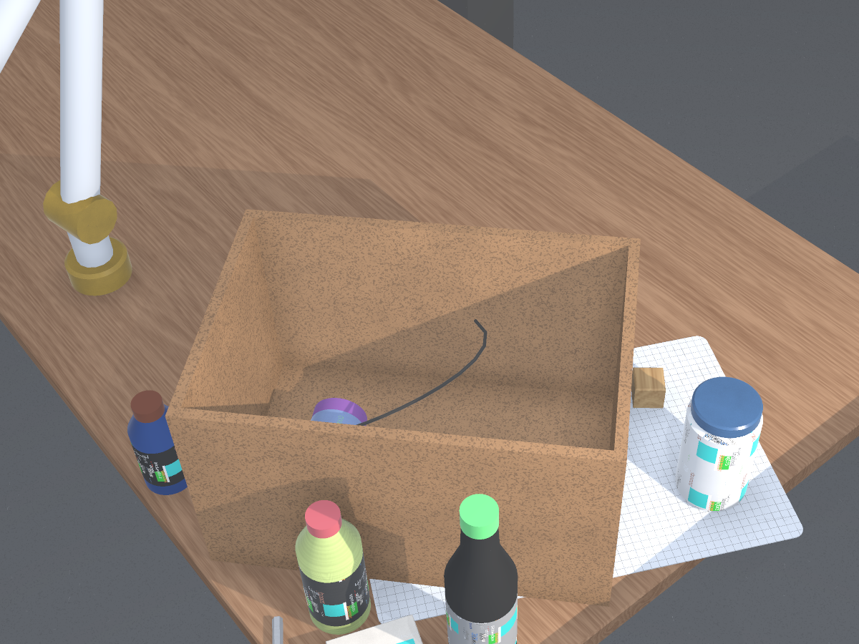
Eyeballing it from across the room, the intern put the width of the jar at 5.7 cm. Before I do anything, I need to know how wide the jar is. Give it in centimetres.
6.7 cm.
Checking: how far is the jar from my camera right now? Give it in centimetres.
111 cm.
